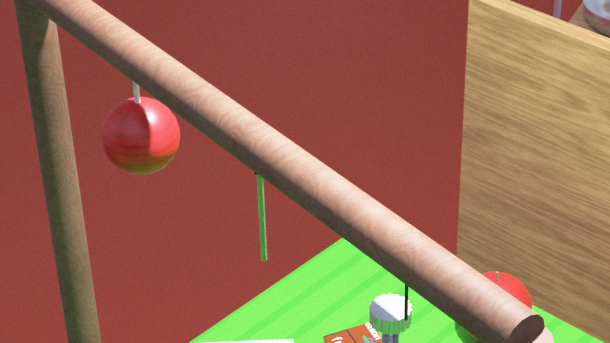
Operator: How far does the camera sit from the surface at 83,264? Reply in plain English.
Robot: 93.1 centimeters.
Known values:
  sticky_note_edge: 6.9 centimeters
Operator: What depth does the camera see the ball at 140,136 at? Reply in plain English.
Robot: Close to 75.4 centimeters.
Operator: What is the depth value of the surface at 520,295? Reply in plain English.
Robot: The surface at 520,295 sits about 119.9 centimeters away.
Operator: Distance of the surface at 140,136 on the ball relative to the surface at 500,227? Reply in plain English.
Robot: I get 80 centimeters.
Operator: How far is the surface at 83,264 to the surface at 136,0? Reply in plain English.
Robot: 252.1 centimeters or so.
